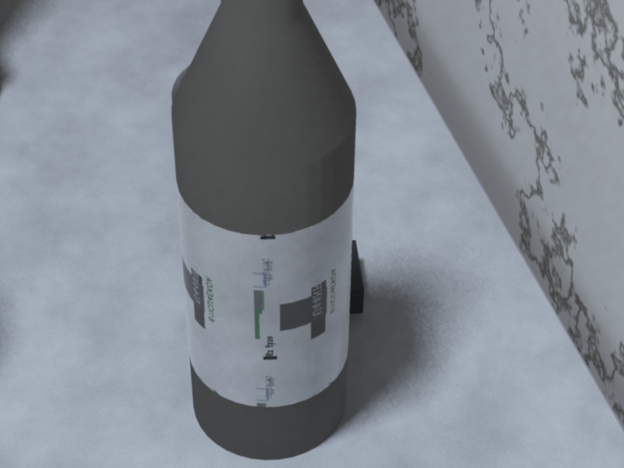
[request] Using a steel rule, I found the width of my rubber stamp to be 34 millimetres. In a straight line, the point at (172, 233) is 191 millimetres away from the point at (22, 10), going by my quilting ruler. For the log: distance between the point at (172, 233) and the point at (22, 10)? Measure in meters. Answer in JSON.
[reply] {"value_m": 0.191}
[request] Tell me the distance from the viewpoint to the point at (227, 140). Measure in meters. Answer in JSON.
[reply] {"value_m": 0.473}
